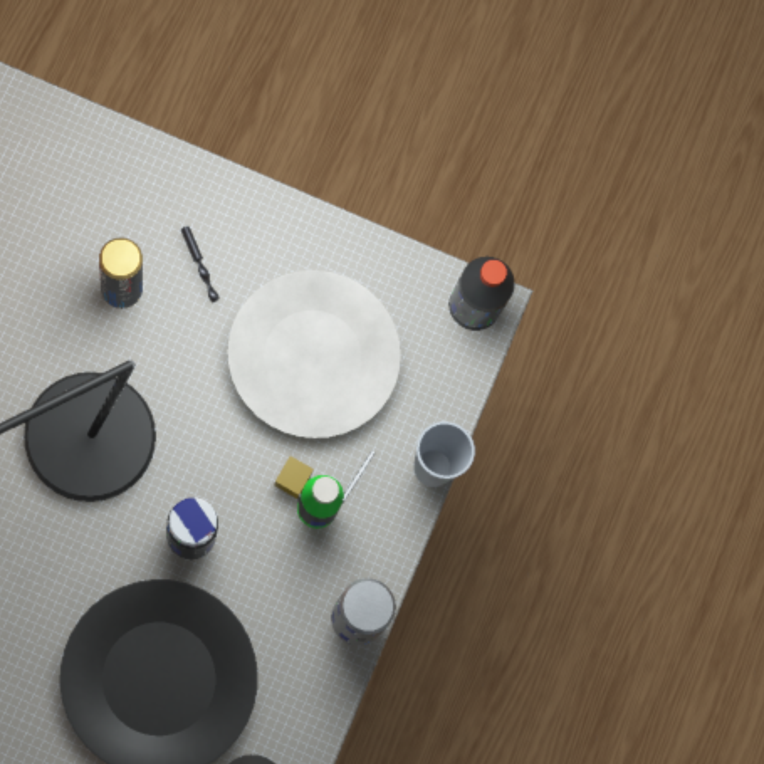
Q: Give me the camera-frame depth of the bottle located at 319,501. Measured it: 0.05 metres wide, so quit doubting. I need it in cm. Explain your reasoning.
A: True size = 5.0 cm (as stated)
Opposite edges: (303, 493), (339, 511)
Size in pixels = √((339 − 303)² + (511 − 493)²) = 40 px
Focal length ≈ 2010 px
Distance = focal length × true size / size in pixels = 2010 × 5.0 / 40 = 251.2 cm
